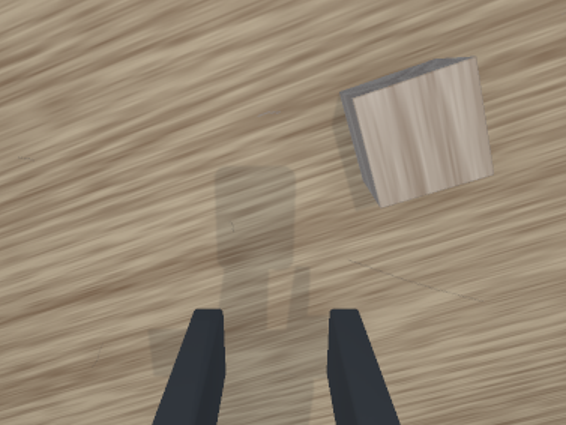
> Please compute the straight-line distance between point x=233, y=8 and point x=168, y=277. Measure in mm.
118 mm
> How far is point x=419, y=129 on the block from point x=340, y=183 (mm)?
51 mm
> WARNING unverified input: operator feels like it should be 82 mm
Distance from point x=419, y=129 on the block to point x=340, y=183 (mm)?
51 mm
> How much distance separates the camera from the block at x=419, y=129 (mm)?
130 mm
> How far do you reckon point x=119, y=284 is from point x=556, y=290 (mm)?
204 mm
